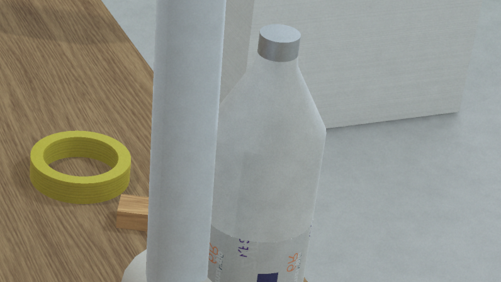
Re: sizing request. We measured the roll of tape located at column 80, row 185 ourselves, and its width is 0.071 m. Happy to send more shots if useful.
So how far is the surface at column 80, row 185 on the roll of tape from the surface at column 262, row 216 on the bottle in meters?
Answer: 0.249 meters
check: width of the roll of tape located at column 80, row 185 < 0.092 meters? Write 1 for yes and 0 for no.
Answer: 1
